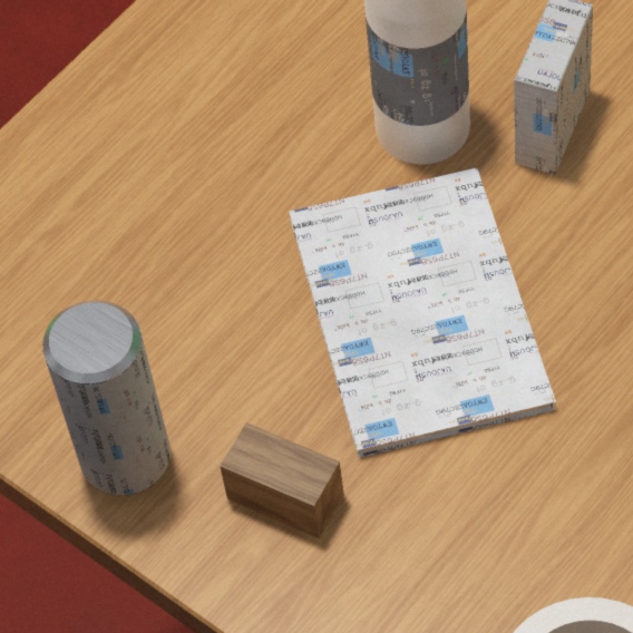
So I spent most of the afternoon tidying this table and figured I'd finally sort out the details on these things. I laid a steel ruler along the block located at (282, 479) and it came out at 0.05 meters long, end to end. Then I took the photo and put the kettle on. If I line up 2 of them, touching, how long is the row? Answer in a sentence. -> It works out to 0.1 meters.
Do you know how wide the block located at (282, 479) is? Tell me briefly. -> 0.03 meters wide.
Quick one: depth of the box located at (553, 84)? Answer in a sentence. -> The camera is 1.05 meters from the box located at (553, 84).
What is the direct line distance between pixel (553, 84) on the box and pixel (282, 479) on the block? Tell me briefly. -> Straight line: 0.21 meters.
